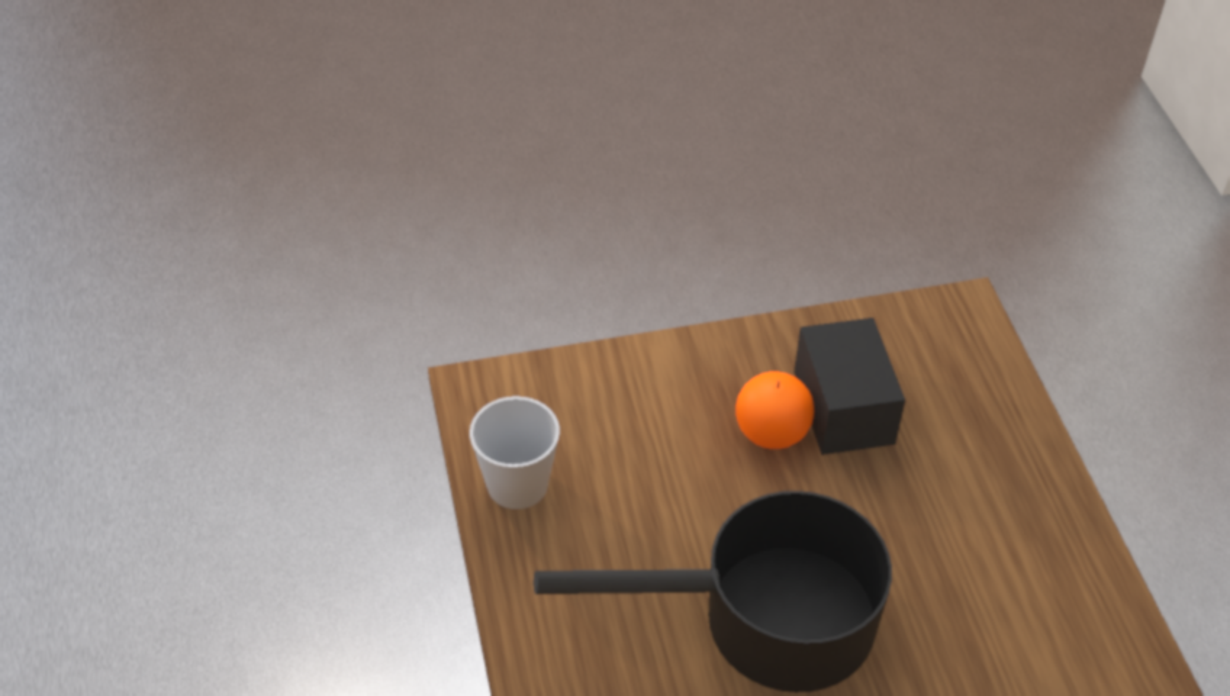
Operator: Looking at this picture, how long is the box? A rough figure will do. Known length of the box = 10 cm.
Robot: 10 cm
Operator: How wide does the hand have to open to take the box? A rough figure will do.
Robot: about 6 cm
